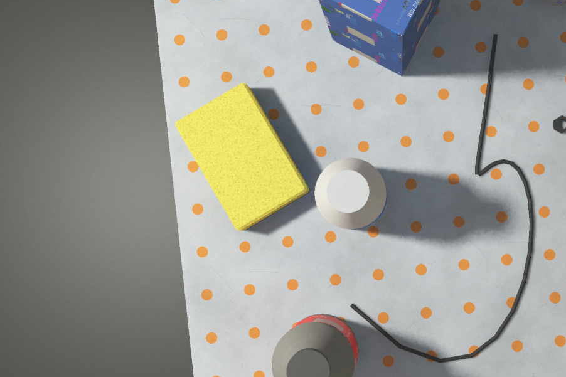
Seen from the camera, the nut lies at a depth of 97.2 centimeters.
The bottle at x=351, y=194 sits 83.2 centimeters from the camera.
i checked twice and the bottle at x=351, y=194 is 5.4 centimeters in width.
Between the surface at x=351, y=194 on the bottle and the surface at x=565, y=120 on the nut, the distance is 24.1 centimeters.
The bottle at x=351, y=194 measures 5.4 centimeters across.
